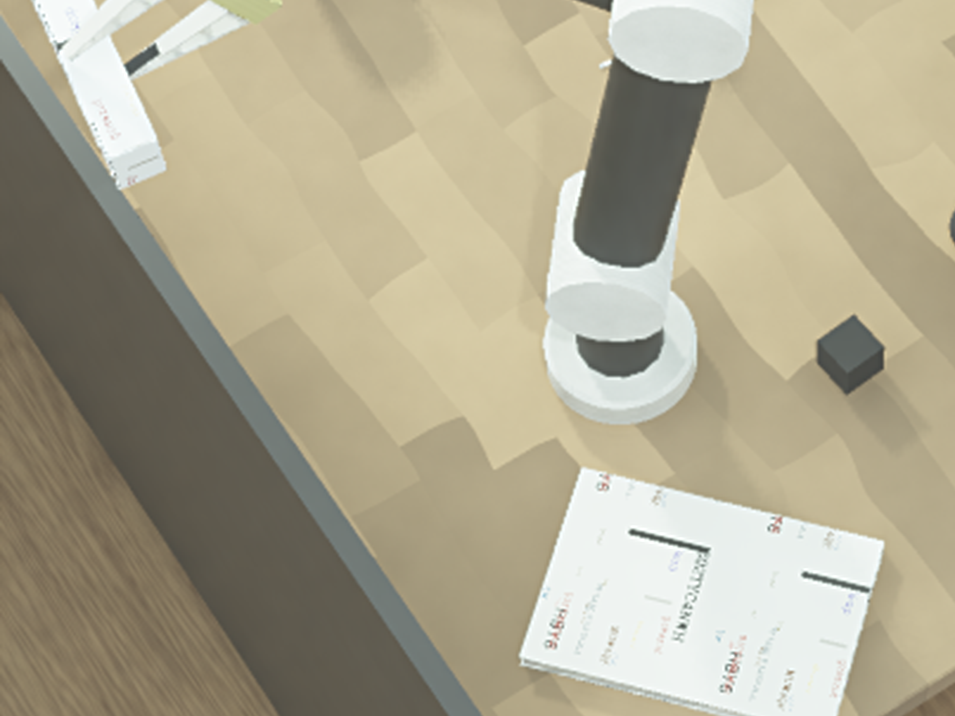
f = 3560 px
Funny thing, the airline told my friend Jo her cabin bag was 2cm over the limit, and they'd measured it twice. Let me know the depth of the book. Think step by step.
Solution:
Actual size: about 24.1 cm
Edge pixels: (550, 565), (855, 642)
Size in the image = sqrt((855 - 550)^2 + (642 - 565)^2) = 315 px
Distance = focal length * actual size / size in the image = 3560 * 24.1 / 315 = 272.4 cm
